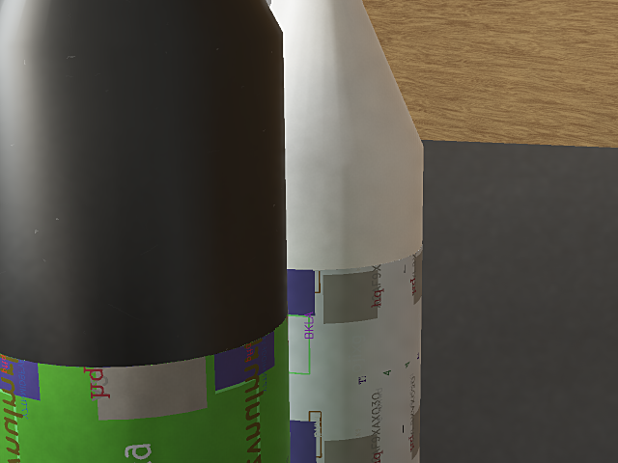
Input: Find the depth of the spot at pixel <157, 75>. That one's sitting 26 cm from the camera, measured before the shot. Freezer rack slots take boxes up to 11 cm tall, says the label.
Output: 26 cm.
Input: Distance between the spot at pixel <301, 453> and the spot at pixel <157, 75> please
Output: Roughly 18 cm.
